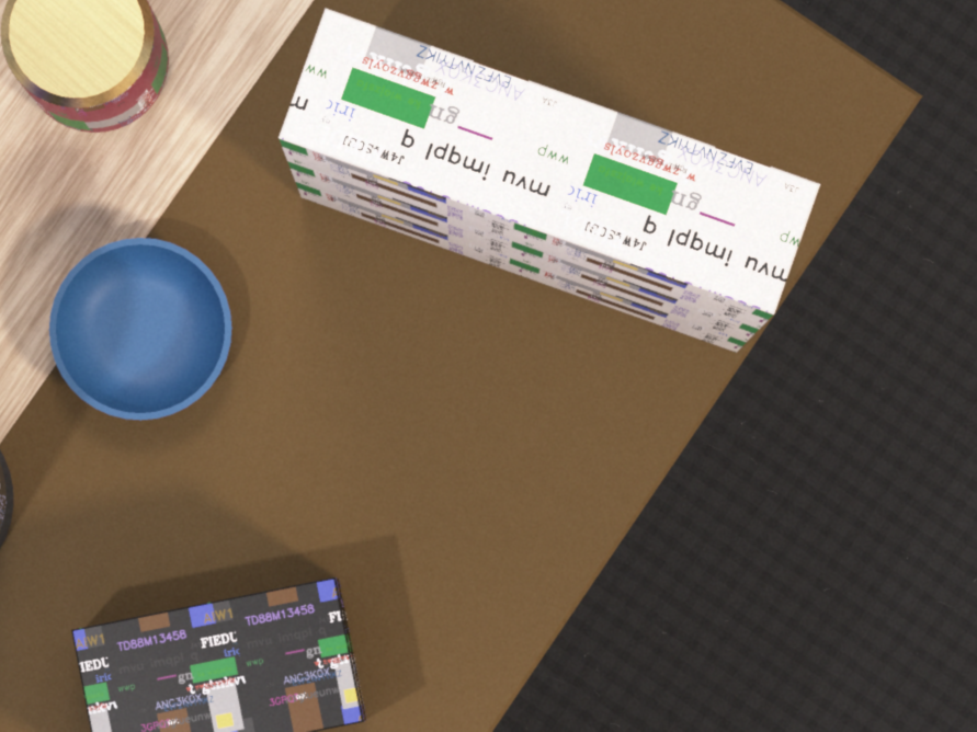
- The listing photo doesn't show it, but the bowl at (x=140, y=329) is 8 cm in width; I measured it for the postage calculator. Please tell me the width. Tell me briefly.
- 8 cm wide.
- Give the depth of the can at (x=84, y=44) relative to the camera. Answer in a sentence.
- That's 225 cm.
